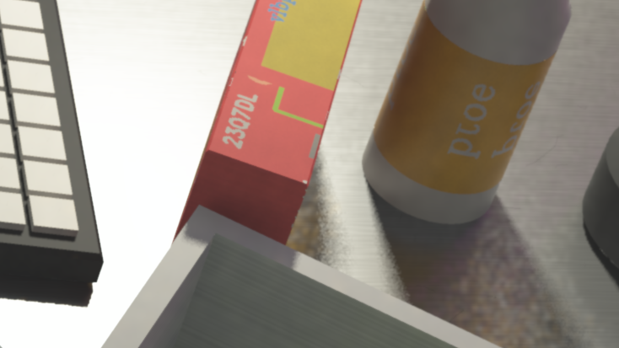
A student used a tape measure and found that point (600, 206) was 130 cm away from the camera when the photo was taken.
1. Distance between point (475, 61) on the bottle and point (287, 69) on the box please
9.8 cm
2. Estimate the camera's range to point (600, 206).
130 cm
